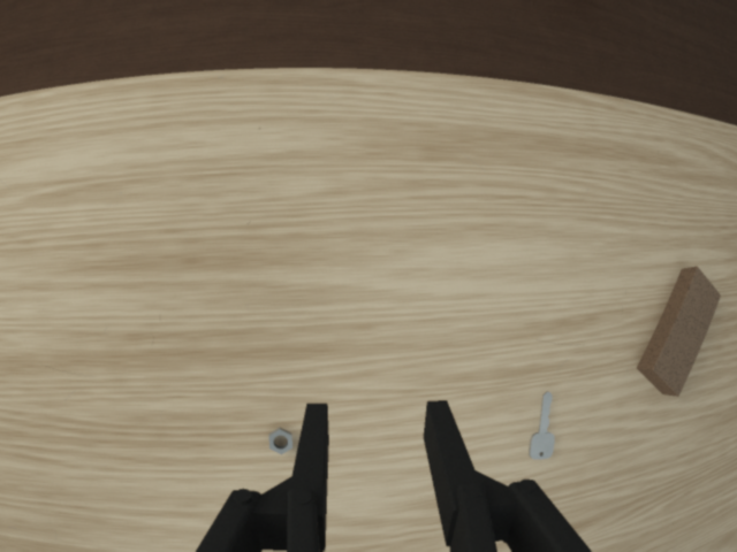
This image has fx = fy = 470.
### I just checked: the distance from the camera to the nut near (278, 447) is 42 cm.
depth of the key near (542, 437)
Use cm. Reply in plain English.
The camera is 47.4 cm from the key near (542, 437).

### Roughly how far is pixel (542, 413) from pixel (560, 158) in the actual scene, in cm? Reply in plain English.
It comes to 29.4 cm.

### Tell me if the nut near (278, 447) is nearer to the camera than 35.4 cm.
nope

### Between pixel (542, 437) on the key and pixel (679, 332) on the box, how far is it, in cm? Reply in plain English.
22 cm

